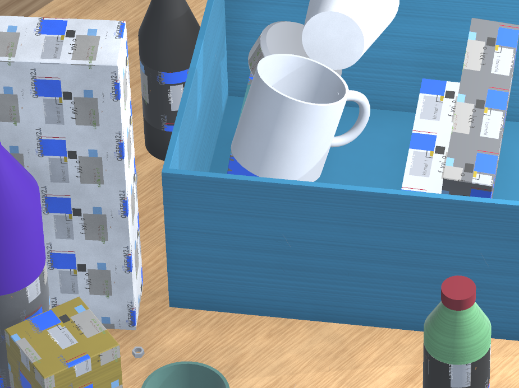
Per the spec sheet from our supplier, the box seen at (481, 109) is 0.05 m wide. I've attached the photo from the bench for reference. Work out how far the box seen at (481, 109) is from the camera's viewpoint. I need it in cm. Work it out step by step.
Actual span ≈ 5.0 cm, as given
Endpoints: (456, 105), (506, 113)
Span in pixels = √((506 - 456)² + (113 - 105)²) = 51 px
Focal length ≈ 3370 px
Depth = focal length · actual span / span in pixels = 3370 · 5.0 / 51 = 330.4 cm
